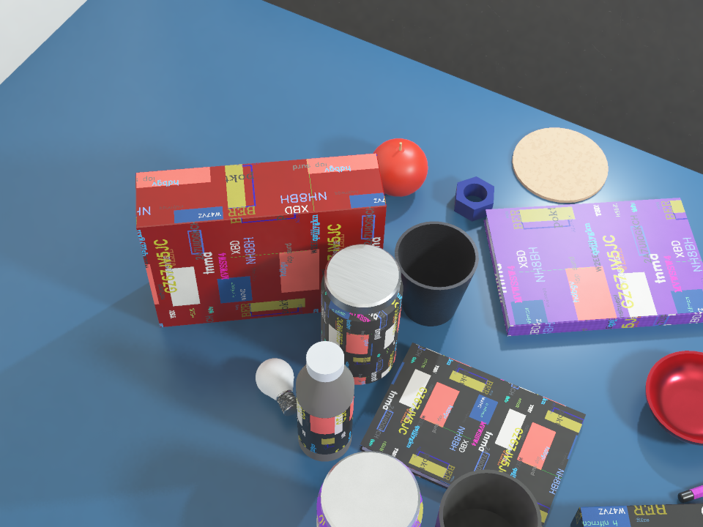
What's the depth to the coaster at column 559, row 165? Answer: ~113.3 centimeters
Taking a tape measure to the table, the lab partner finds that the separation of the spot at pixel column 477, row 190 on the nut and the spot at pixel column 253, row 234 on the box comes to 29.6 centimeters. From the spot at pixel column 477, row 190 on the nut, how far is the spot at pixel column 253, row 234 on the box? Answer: 29.6 centimeters
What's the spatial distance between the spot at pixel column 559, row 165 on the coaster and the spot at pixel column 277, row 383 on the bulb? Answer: ~40.6 centimeters
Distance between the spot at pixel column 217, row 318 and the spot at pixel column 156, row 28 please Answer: ~41.7 centimeters
